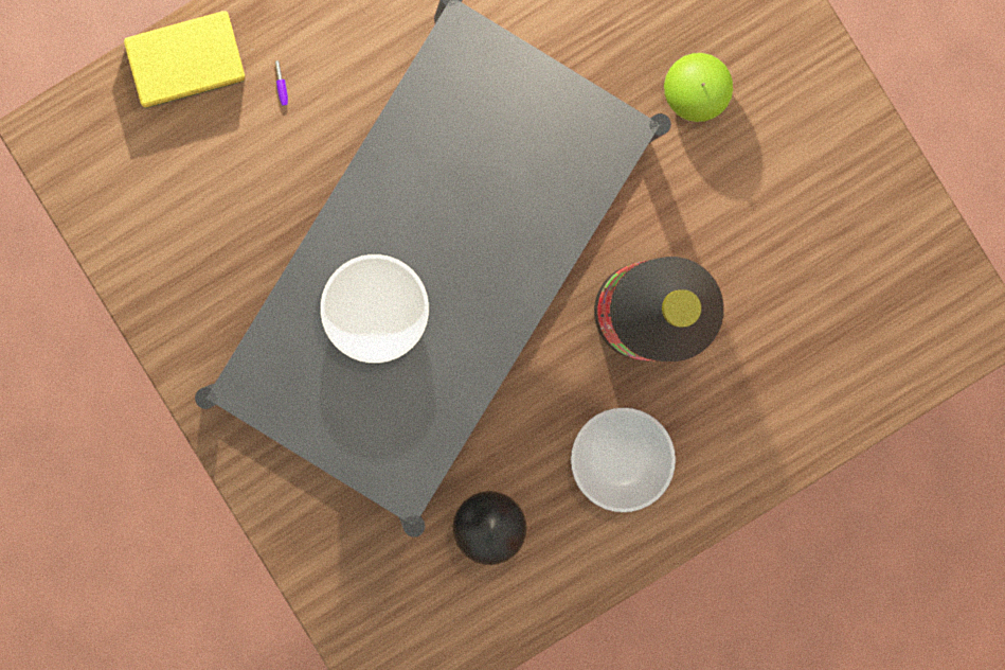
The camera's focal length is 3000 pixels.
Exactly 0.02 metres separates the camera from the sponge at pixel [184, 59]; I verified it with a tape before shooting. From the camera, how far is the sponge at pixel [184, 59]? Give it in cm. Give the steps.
0.02 metres can't be right, so I'll go by the picture.
Physical size ≈ 6.6 cm
Edge pixels: (175, 24), (194, 95)
Size in pixels = √((194 − 175)² + (95 − 24)²) = 73 px
Distance from the camera = focal length × physical size ÷ size in pixels = 3000 × 6.6 ÷ 73 = 271.2 cm
